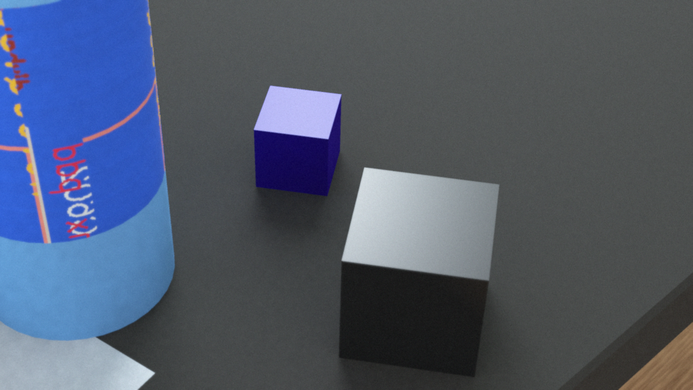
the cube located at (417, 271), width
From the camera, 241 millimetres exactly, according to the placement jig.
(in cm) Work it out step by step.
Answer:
Distance = 24.1 cm (given)
Edges: (341, 261), (488, 281)
Span in pixels = sqrt((488 - 341)**2 + (281 - 261)**2) = 148 px
Focal length ~ 1170 px
Real span = distance * span in pixels / focal length = 24.1 * 148 / 1170 = 3.0 cm
